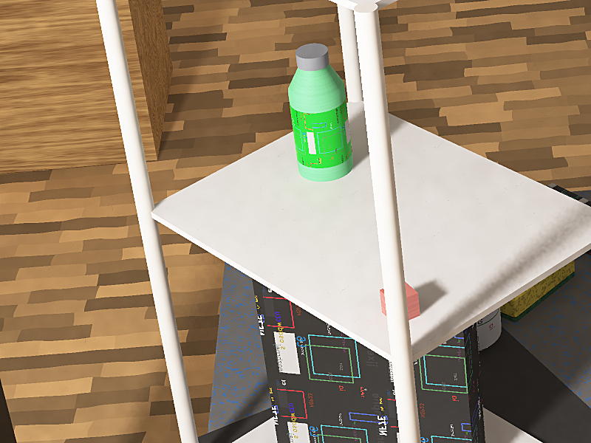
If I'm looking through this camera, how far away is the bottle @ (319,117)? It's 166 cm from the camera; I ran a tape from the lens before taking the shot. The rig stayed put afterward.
166 cm.

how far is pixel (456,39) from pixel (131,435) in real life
144 cm.

